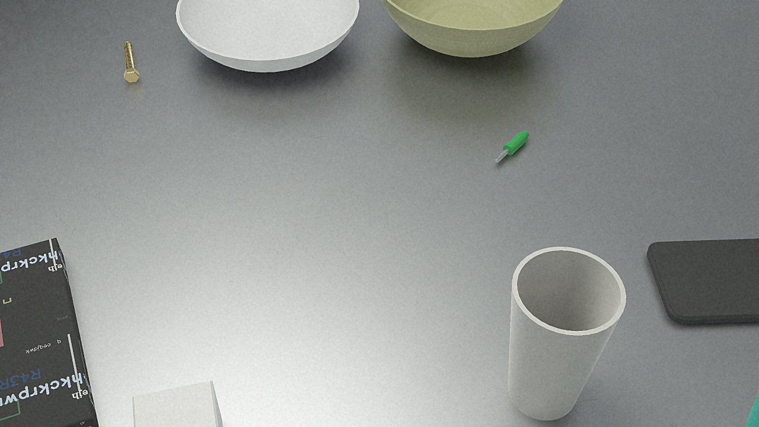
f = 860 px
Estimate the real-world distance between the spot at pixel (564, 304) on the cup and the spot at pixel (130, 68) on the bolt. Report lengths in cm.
Somewhere around 48.2 cm.
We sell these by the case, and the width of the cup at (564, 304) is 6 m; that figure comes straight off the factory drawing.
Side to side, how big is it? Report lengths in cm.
That 6 m doesn't fit this picture. I'd estimate 6 cm.
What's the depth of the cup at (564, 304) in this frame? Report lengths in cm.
The camera is 55.7 cm from the cup at (564, 304).
